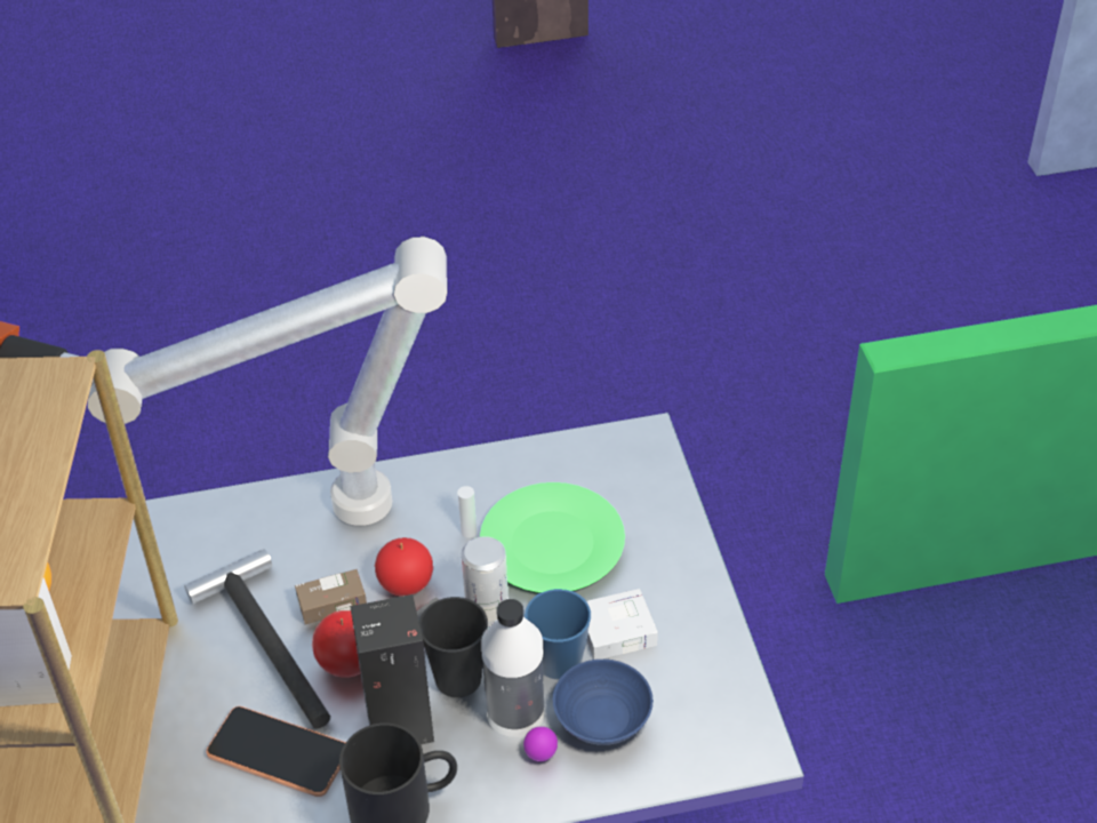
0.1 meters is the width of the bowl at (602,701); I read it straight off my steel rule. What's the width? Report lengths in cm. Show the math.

True span = 10.0 cm (given)
Answer: 10.0 cm
